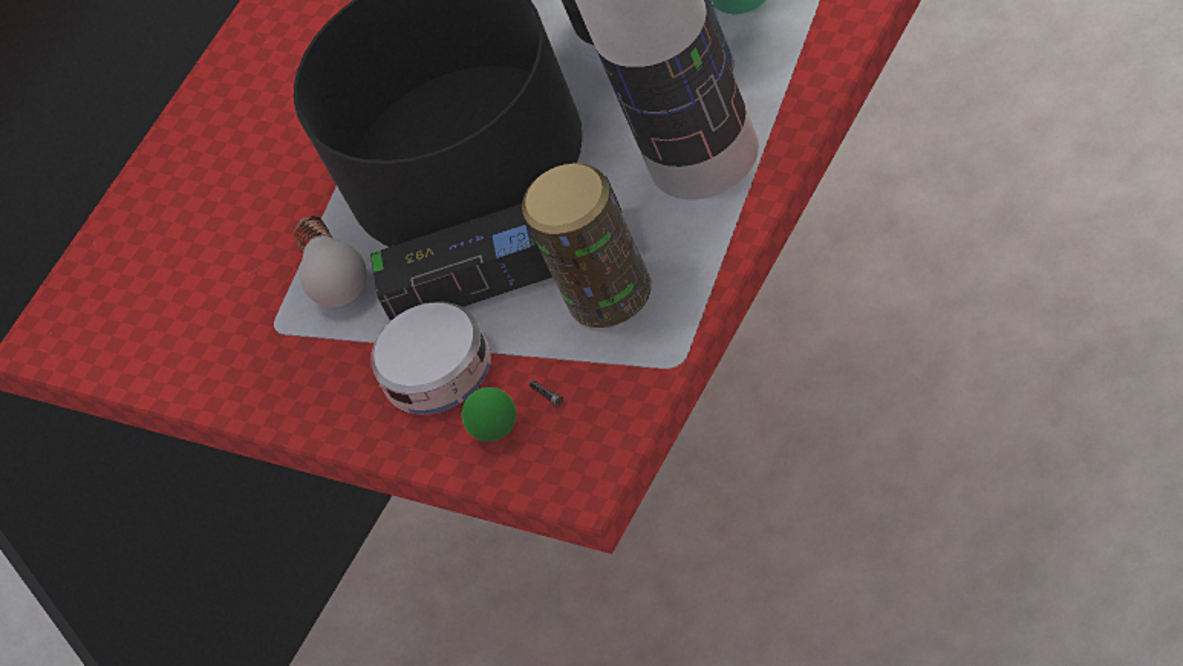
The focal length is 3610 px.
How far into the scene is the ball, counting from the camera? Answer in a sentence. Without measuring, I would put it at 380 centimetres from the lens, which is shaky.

The range from the camera to the ball is 263 centimetres.

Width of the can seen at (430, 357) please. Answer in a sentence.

The width across the can seen at (430, 357) works out to 8 centimetres.

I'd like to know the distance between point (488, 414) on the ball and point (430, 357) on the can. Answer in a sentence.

Between point (488, 414) on the ball and point (430, 357) on the can, the distance is 8 centimetres.

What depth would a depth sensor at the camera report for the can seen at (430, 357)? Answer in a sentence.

Relative to the camera, the can seen at (430, 357) sits at a depth of 267 centimetres.

